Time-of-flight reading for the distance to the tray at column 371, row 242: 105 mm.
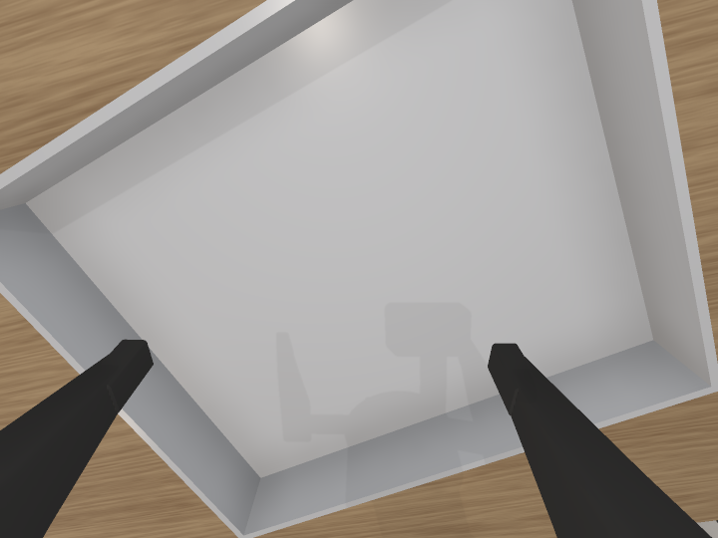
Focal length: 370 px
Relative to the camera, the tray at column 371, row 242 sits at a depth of 105 mm.
